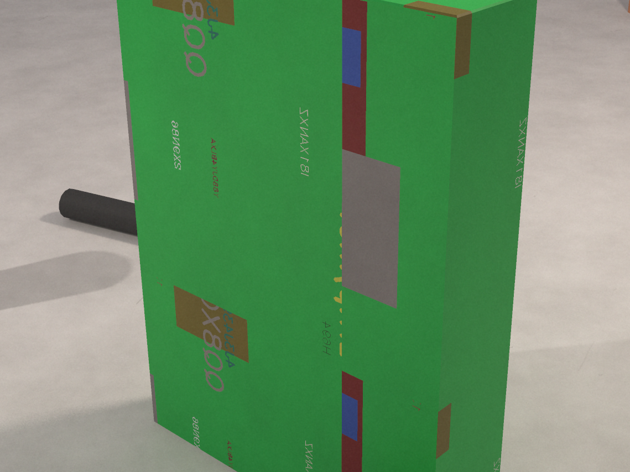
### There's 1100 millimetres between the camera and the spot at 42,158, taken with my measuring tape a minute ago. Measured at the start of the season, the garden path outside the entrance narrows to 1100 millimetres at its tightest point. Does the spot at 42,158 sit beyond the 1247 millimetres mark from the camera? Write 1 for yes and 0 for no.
0

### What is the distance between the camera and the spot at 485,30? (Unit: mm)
about 444 millimetres

